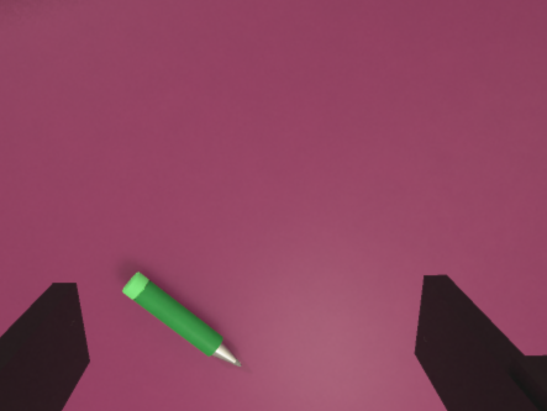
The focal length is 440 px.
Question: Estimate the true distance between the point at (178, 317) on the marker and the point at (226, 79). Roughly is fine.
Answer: Around 6 inches

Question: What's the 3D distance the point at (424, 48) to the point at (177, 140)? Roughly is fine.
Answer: Around 7 inches

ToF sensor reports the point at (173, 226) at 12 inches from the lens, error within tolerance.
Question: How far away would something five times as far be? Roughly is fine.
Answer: 60 inches

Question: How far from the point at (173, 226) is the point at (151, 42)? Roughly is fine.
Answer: Around 5 inches

